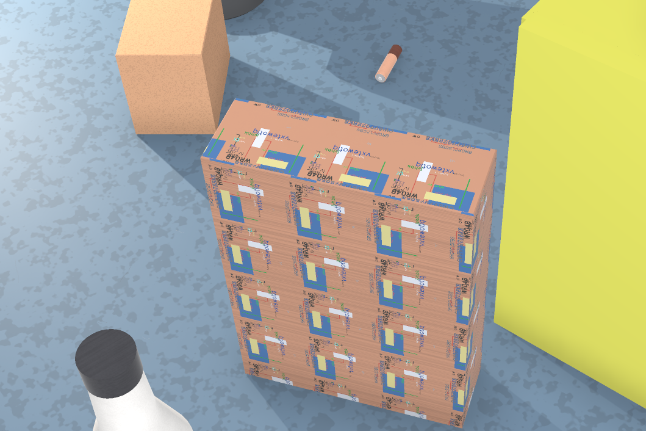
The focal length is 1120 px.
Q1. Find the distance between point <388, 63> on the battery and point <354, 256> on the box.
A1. My estimate is 15.4 inches.

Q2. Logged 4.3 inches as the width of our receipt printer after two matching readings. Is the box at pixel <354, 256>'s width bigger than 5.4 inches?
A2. yes

